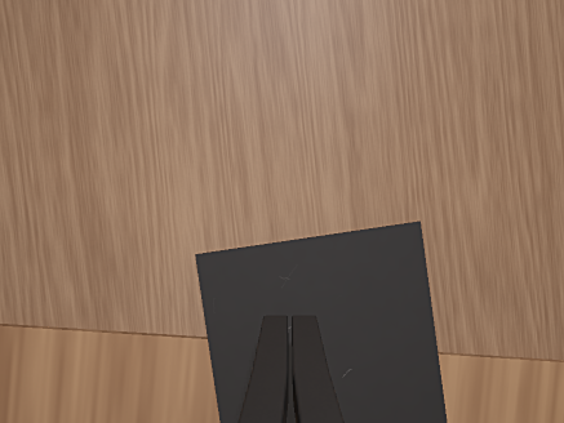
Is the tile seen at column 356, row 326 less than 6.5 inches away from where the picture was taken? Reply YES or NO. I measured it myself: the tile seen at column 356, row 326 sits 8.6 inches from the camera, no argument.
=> NO.
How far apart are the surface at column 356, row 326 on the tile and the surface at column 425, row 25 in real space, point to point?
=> 5.7 inches.
